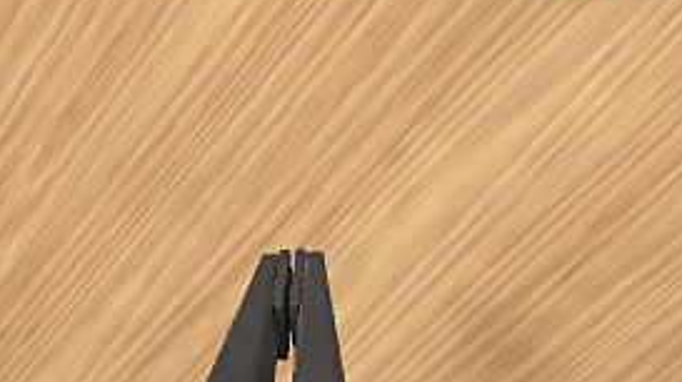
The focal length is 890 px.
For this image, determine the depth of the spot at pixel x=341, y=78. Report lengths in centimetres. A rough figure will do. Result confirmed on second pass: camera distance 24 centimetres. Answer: 24 centimetres
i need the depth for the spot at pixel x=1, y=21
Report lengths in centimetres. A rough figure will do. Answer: 23 centimetres
